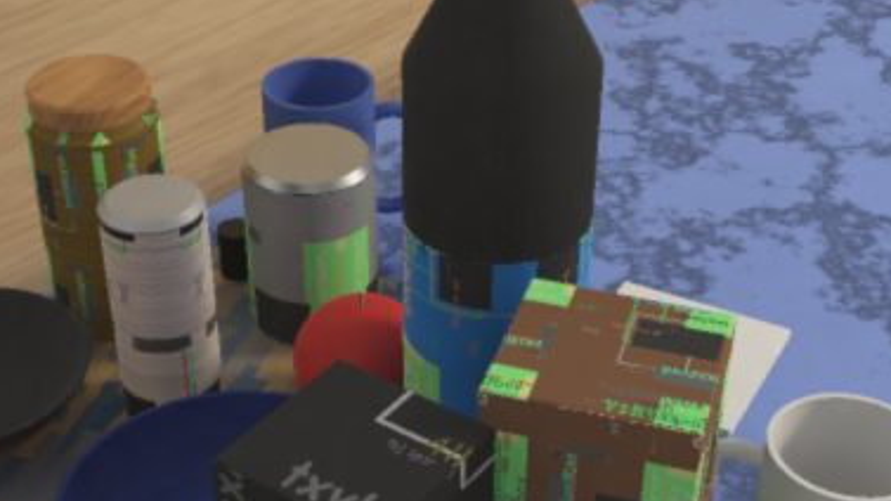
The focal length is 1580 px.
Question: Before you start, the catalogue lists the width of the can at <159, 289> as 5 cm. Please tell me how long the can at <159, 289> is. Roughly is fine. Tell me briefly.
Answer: 12 cm.

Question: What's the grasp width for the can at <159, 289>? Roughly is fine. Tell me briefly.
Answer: 5 cm wide.

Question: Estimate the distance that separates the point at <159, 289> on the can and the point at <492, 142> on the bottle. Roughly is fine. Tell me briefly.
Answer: Straight line: 21 cm.

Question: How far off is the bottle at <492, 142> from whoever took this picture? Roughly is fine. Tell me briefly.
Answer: Depth: 67 cm.

